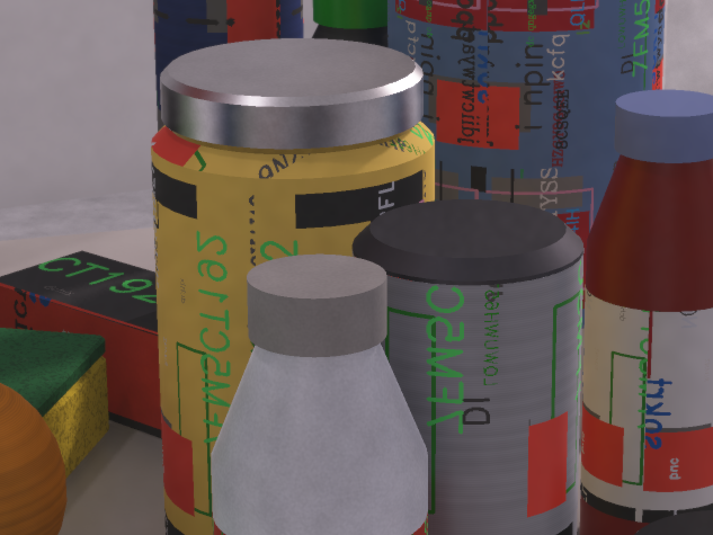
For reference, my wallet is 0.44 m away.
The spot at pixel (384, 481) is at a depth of 0.51 m.
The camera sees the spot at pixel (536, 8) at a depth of 0.73 m.
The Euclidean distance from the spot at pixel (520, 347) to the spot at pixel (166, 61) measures 0.34 m.
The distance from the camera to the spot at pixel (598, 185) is 0.75 m.
